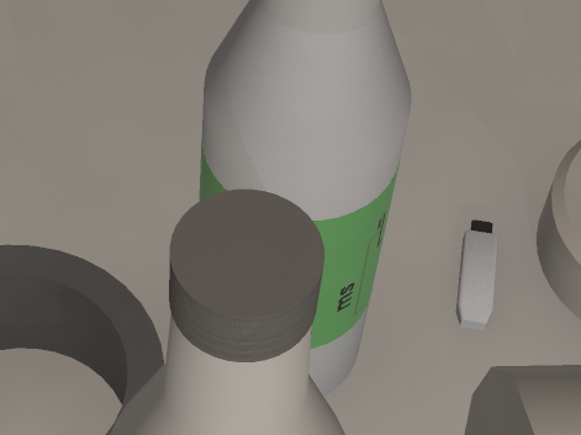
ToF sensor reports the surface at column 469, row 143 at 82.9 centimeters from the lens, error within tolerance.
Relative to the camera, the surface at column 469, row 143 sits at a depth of 82.9 centimeters.
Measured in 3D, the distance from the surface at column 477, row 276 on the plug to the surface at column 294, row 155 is 22.3 centimeters.
